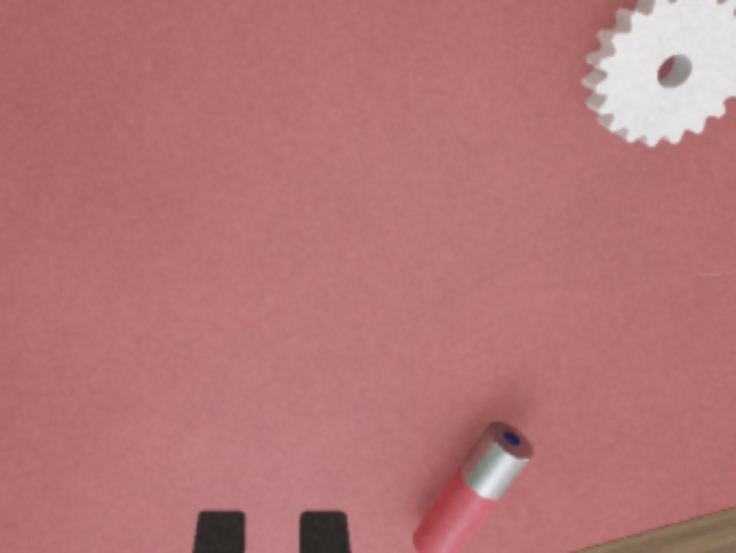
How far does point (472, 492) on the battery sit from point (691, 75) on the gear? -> 15.6 cm
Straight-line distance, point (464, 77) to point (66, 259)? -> 13.5 cm
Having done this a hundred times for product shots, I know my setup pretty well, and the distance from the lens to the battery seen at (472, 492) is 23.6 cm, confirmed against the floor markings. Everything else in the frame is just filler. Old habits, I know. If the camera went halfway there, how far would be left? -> 11.8 cm
